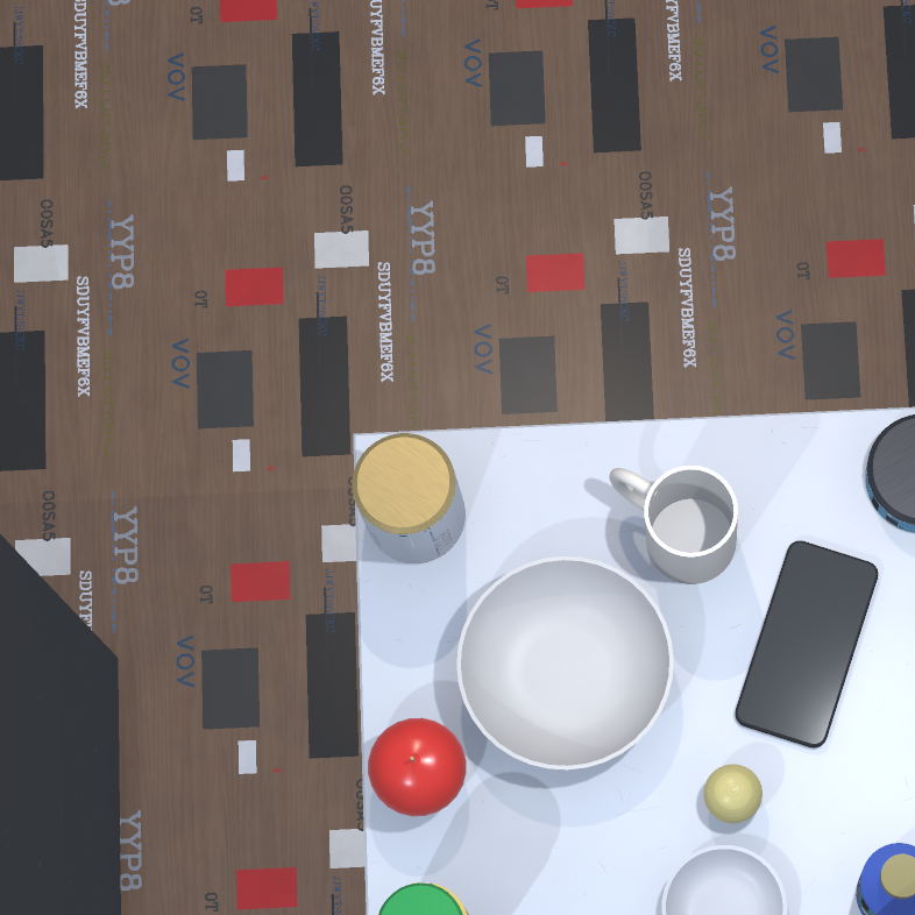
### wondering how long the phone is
0.14m

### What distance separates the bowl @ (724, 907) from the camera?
2.43m

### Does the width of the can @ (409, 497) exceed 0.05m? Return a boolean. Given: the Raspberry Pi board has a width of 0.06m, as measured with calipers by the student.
True

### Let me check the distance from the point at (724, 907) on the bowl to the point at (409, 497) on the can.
0.37m

